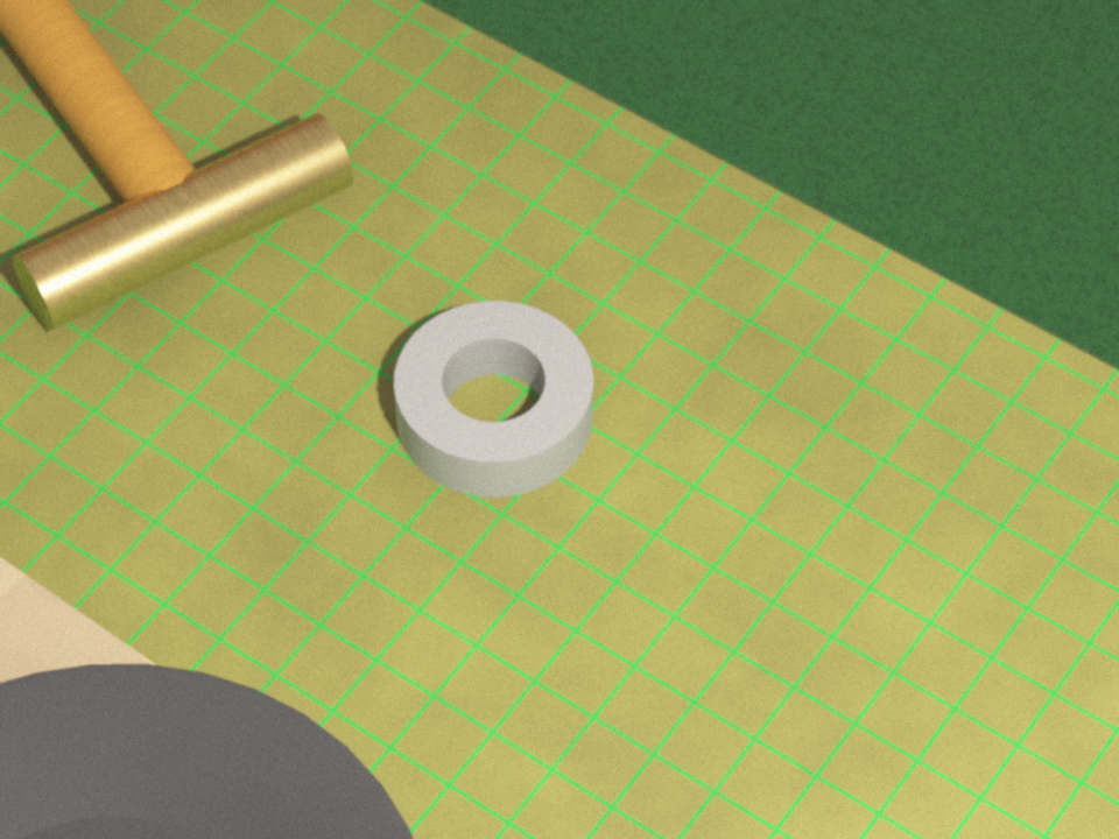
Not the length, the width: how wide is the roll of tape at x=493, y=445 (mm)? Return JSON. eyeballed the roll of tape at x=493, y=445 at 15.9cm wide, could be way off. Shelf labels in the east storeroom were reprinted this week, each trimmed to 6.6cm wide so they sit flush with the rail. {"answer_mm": 60}
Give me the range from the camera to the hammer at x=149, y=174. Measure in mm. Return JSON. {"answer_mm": 956}
